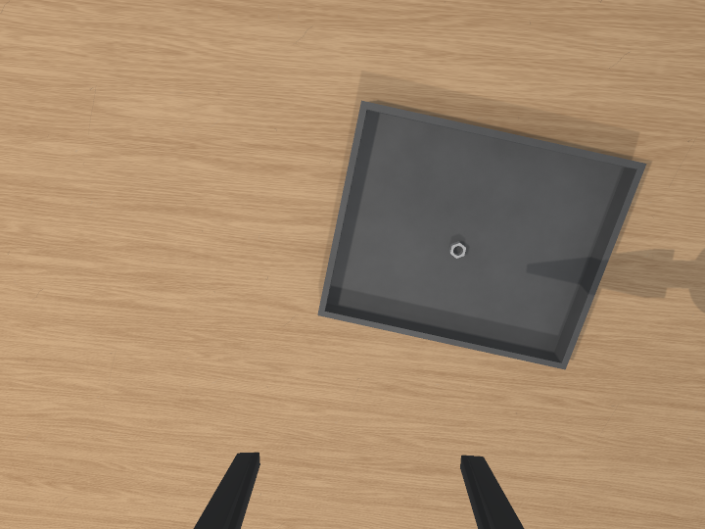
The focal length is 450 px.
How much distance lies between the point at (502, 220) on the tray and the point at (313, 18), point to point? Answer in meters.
0.234
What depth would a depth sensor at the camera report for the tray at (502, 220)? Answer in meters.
0.403
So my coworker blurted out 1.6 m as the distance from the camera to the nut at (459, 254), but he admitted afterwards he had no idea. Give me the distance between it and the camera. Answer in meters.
0.41
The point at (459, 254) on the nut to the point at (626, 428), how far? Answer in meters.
0.256
